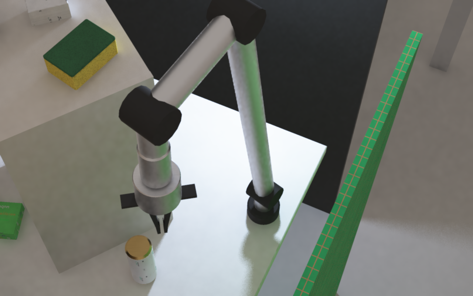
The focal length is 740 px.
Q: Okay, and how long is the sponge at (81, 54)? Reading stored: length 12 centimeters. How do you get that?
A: Real size ≈ 12.0 cm, as given
There's nothing to calculate: the length is 12.0 cm.
